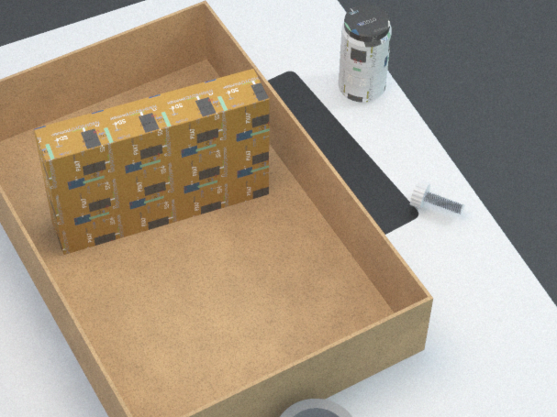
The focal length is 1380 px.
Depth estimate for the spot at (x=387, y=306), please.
1.83 m
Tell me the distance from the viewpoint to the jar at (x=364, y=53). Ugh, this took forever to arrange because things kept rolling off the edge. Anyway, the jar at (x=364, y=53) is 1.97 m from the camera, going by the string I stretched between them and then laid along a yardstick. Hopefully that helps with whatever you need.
1.97 m
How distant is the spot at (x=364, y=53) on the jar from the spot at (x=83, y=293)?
0.52 m
